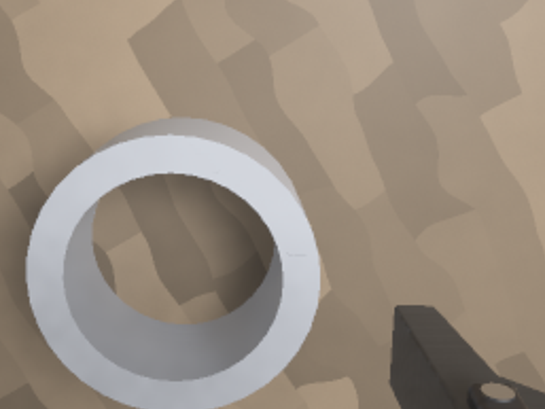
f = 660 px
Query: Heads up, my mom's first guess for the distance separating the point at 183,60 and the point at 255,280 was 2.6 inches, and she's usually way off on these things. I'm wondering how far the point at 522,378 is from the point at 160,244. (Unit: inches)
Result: 6.5 inches
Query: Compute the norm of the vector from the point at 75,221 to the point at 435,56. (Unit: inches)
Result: 5.9 inches
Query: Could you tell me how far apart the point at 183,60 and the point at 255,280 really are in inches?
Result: 3.8 inches
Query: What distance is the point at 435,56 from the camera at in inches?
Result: 10.3 inches
